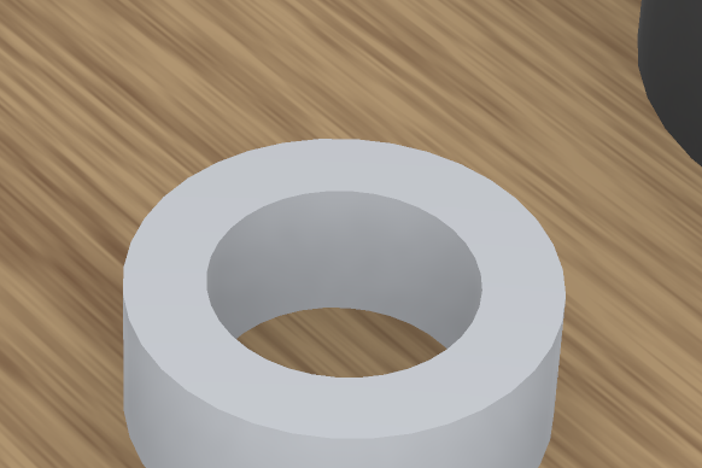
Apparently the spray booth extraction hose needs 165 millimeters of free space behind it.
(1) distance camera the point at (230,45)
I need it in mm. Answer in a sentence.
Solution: It's about 468 mm away.
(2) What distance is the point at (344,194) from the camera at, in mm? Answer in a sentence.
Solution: I'd estimate 418 mm.
